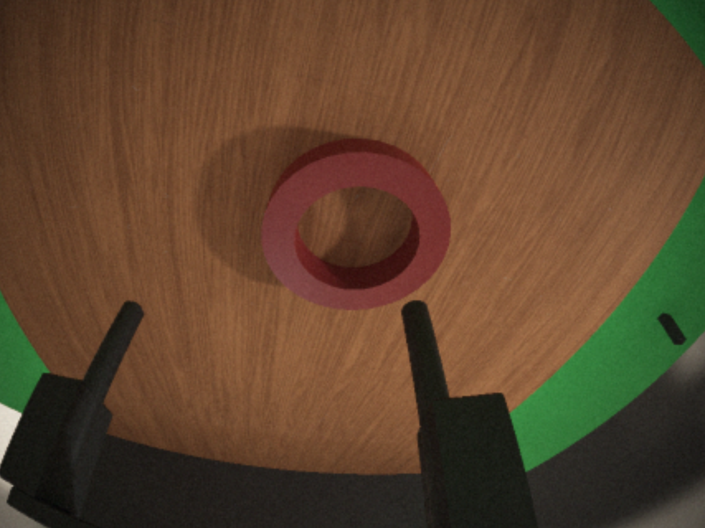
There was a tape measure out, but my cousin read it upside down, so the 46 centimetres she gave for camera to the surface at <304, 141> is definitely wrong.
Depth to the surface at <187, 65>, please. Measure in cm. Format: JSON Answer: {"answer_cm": 14.6}
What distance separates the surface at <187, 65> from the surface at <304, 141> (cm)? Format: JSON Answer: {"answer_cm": 8.2}
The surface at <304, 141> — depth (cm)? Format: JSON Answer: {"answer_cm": 18.3}
